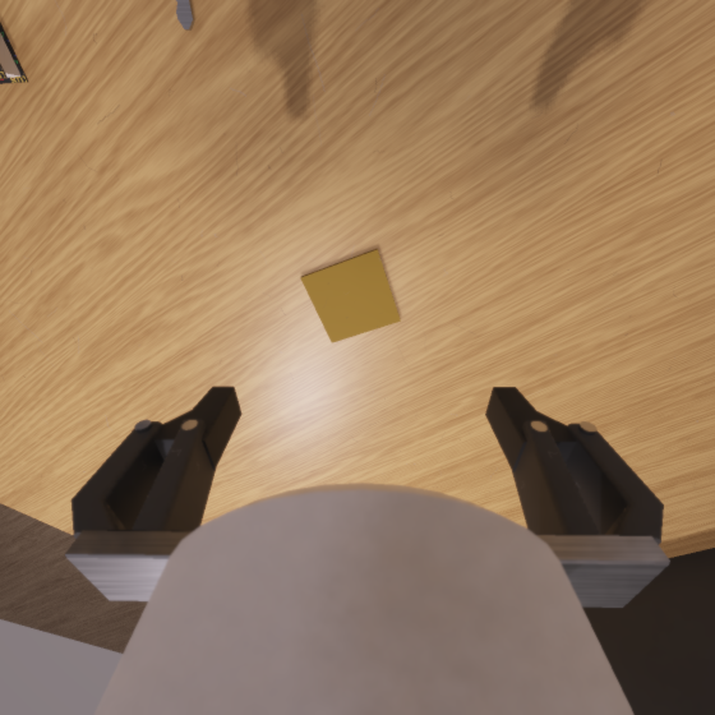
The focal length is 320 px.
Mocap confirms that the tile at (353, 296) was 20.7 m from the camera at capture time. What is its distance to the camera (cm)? About 20.7 cm, going by the photo. Is 20.7 m a typo?
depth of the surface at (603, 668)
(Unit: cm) approx. 4 cm
